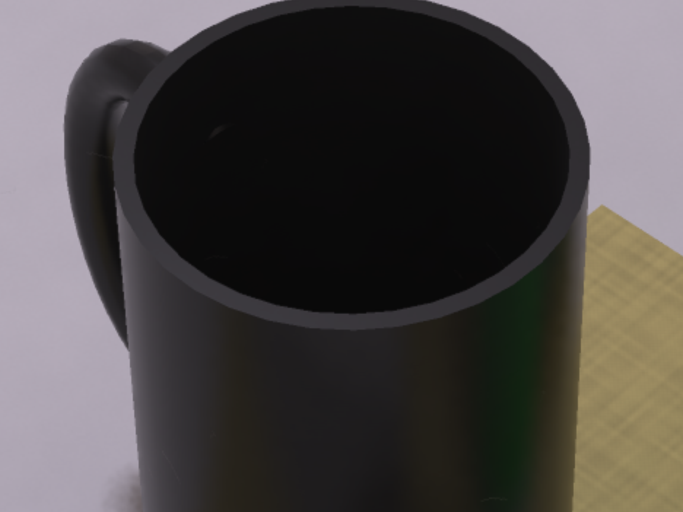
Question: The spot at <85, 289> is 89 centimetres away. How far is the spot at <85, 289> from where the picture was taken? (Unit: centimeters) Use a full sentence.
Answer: The camera depth at the spot at <85, 289> is 89 centimetres.

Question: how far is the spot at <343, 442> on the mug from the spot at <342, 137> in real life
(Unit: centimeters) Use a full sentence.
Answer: A straight line from the spot at <343, 442> on the mug to the spot at <342, 137> would be 9 centimetres long.

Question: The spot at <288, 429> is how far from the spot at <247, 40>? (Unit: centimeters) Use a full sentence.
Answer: From the spot at <247, 40> to the spot at <288, 429> it is 8.7 centimetres.

